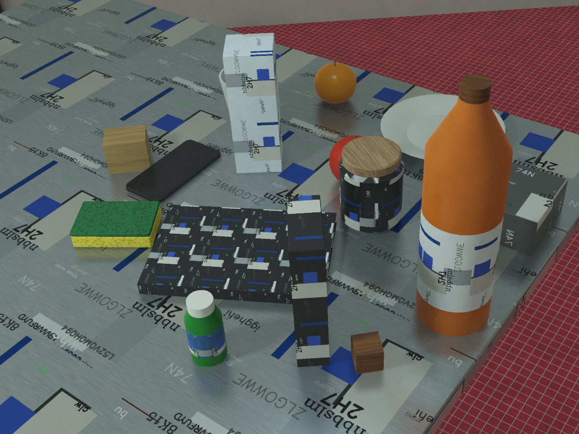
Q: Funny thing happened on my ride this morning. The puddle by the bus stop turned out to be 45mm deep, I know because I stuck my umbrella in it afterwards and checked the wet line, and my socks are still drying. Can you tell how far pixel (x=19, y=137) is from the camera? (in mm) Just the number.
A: 1302
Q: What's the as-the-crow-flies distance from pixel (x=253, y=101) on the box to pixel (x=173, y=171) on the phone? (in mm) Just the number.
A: 175
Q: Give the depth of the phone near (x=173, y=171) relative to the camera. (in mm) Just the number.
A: 1190
